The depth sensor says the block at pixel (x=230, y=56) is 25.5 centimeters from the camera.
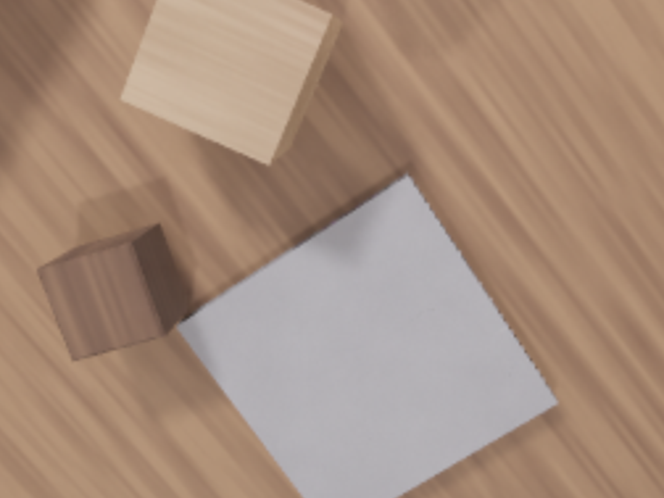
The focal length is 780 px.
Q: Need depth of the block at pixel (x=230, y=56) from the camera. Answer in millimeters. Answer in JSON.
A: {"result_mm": 255}
